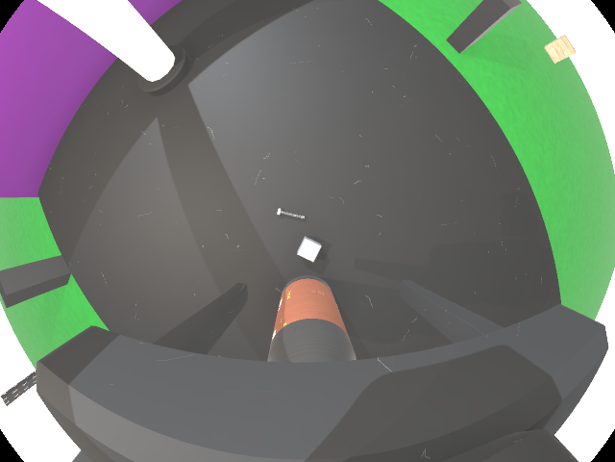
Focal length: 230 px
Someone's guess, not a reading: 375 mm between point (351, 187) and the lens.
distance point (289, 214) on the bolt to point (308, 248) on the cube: 48 mm.
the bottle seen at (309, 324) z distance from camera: 155 mm.
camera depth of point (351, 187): 274 mm.
